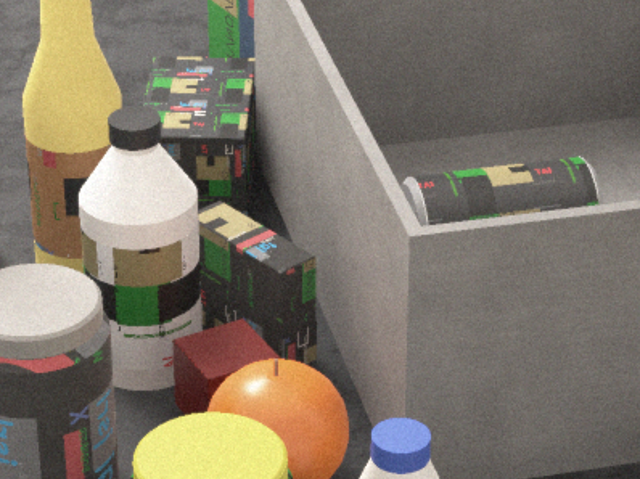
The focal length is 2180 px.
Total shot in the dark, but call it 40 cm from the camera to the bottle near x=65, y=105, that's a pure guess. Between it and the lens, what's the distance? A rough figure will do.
130 cm
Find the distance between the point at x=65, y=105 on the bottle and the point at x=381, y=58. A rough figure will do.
30 cm
